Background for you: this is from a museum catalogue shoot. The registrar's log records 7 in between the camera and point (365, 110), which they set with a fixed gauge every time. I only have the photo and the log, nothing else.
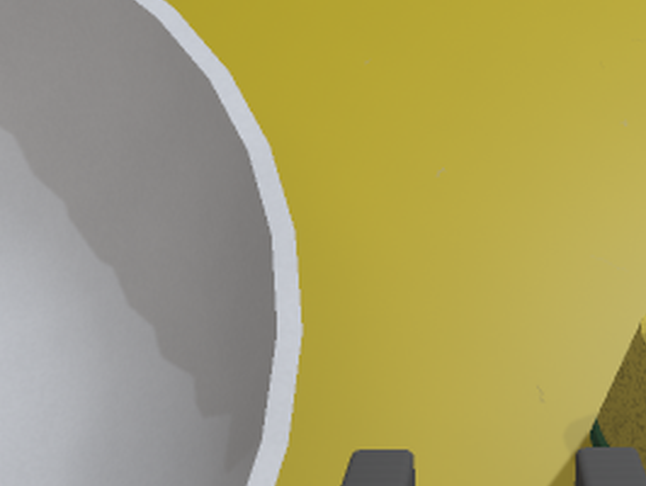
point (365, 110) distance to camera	7 in
